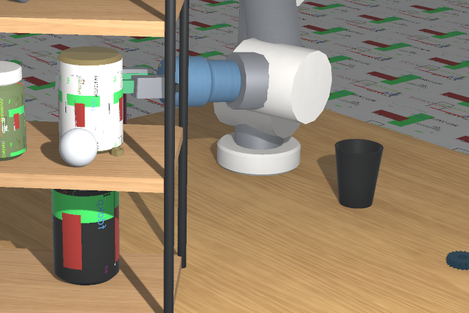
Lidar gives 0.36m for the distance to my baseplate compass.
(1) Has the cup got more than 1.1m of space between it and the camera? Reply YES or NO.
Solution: YES
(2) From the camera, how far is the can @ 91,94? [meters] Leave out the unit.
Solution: 1.33
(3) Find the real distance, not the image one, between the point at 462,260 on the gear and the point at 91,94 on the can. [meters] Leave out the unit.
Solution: 0.54
